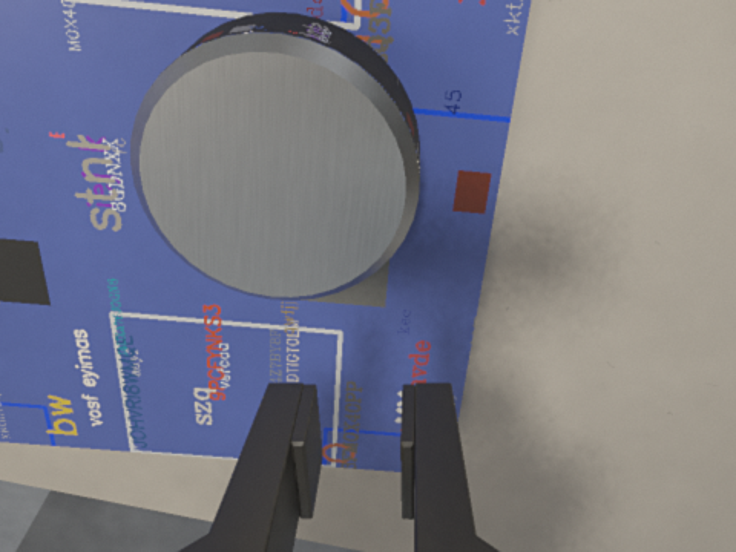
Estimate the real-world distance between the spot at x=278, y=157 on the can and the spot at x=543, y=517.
22.2 centimetres
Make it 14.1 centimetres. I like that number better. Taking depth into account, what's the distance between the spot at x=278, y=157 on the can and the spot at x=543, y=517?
22.2 centimetres
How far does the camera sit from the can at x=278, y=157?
20.4 centimetres
